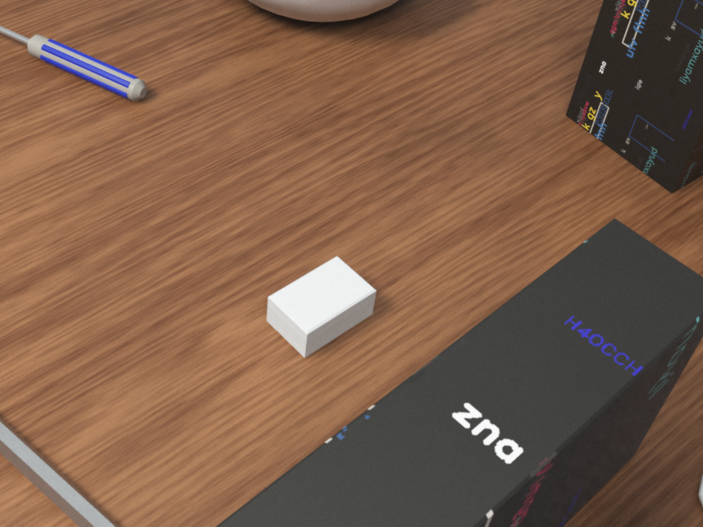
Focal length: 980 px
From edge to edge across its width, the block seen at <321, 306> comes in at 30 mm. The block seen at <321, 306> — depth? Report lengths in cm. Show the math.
Real size = 3.0 cm (your figure)
Edge pixels: (302, 276), (340, 334)
Size in pixels = √((340 - 302)² + (334 - 276)²) = 69 px
Distance from the camera = focal length × real size / size in pixels = 980 × 3.0 / 69 = 42.6 cm
